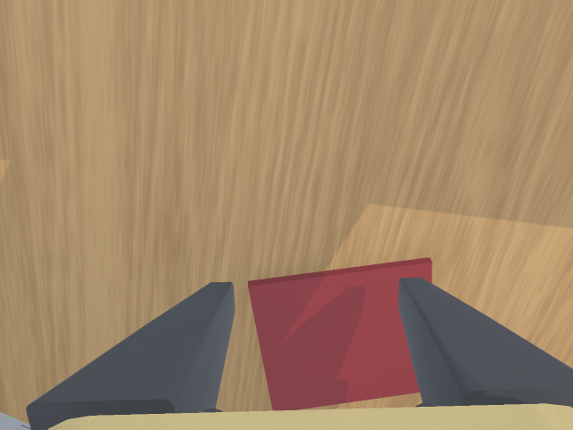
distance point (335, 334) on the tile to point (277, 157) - 7 centimetres
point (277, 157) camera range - 15 centimetres
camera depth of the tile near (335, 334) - 19 centimetres
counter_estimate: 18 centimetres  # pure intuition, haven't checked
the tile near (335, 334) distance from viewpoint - 19 centimetres
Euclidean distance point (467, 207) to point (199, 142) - 9 centimetres
